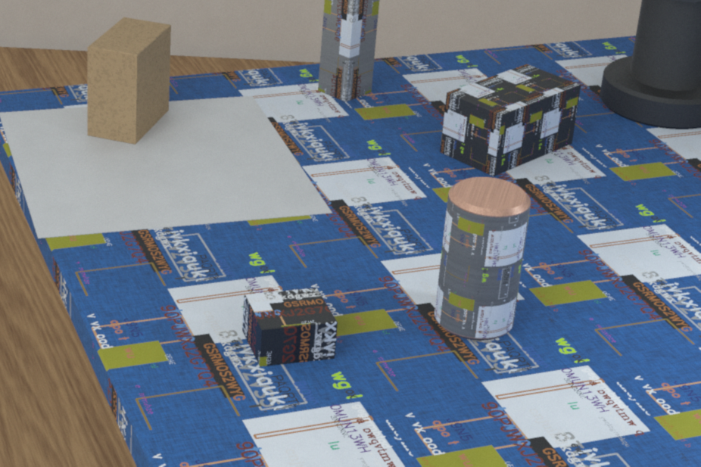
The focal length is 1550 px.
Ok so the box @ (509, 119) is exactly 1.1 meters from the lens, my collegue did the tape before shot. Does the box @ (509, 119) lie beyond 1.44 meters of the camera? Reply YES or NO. NO
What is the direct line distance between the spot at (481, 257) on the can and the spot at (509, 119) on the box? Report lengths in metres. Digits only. 0.24
